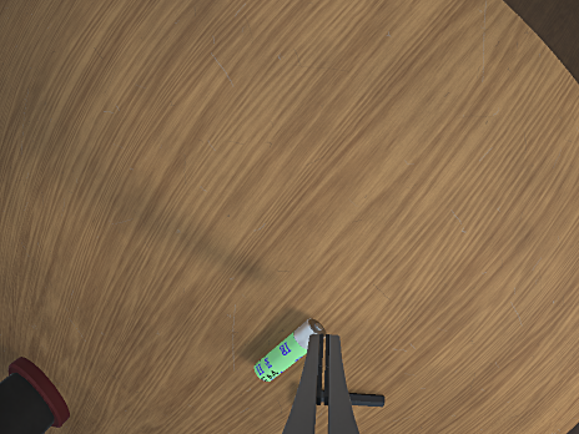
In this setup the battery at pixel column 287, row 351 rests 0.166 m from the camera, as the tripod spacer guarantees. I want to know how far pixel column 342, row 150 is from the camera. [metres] 0.152 m
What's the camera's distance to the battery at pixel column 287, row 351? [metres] 0.166 m
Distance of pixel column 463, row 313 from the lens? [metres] 0.161 m
